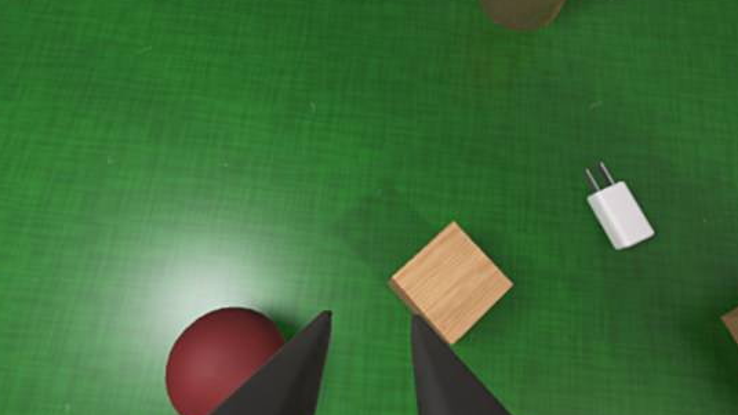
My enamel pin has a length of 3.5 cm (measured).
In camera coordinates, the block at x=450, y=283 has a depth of 25.2 cm.
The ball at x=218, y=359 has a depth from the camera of 22.5 cm.
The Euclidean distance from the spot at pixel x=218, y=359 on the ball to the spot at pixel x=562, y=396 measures 21.8 cm.
